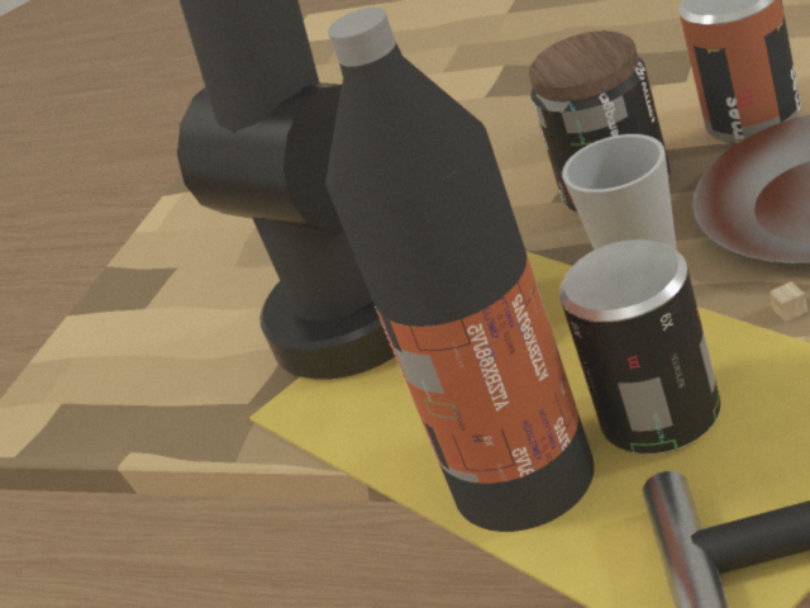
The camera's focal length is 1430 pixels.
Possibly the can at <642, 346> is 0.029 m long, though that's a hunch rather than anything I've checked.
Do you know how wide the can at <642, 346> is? approximately 0.072 m
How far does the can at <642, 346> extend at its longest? approximately 0.126 m
